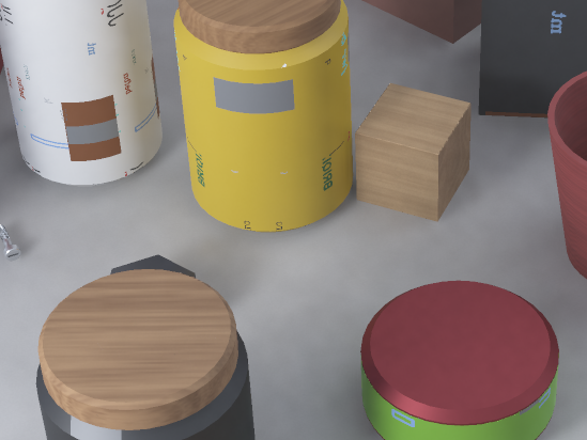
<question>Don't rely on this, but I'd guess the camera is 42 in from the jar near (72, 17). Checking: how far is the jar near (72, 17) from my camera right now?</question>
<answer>31.4 in</answer>
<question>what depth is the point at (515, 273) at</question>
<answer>31.9 in</answer>
